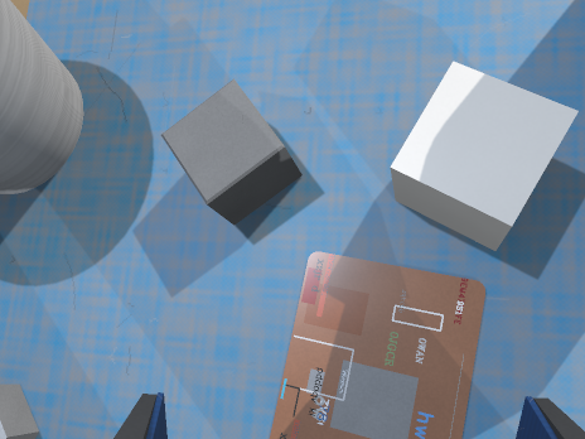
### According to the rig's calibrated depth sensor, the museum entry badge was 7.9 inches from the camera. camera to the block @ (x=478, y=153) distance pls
Maybe 6 inches.

